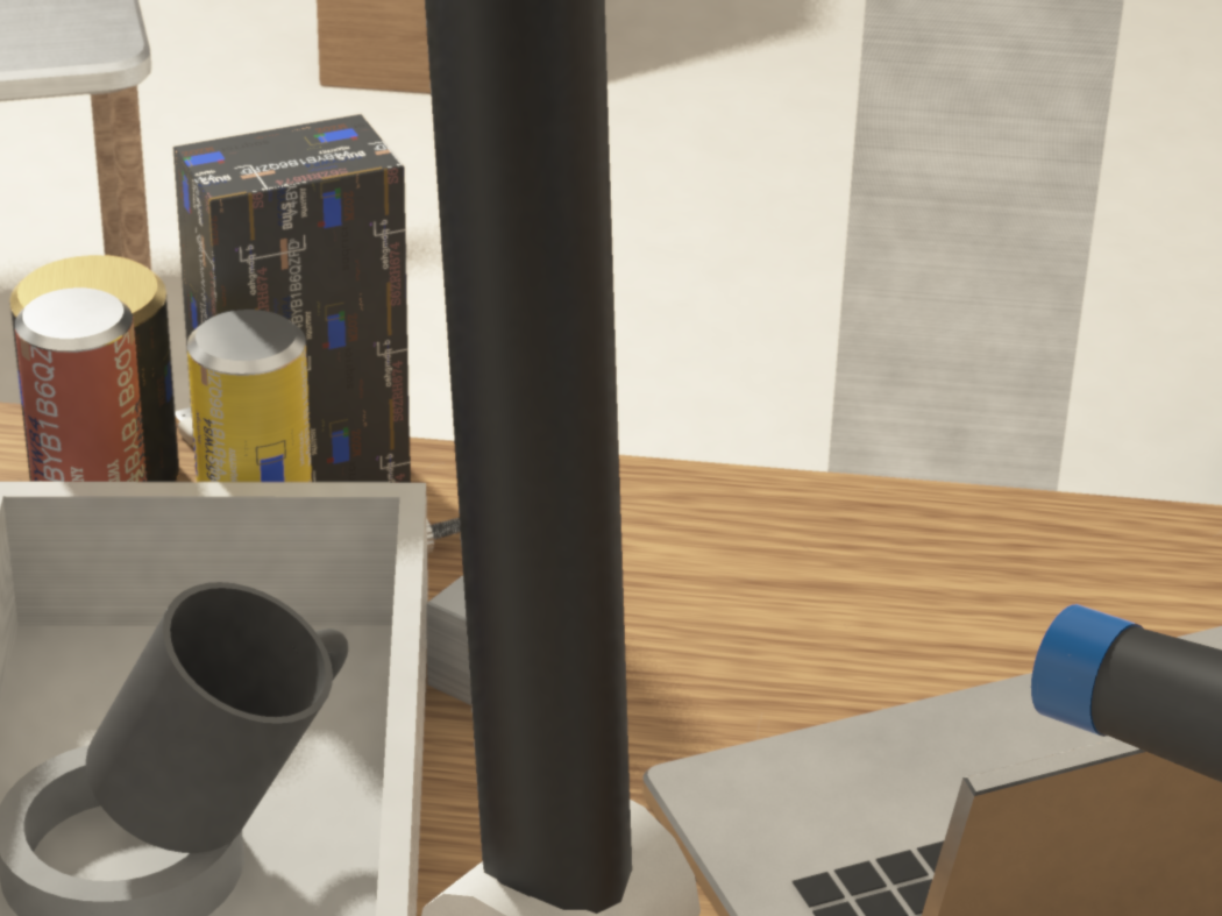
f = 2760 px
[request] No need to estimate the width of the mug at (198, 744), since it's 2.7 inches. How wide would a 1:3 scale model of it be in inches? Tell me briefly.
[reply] Going by the figure you gave, it's 0.9 inches.
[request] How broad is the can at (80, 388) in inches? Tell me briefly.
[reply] Measured across, the can at (80, 388) comes to 2 inches.
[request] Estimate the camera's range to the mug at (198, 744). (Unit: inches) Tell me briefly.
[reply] Relative to the camera, the mug at (198, 744) sits at a depth of 41.3 inches.
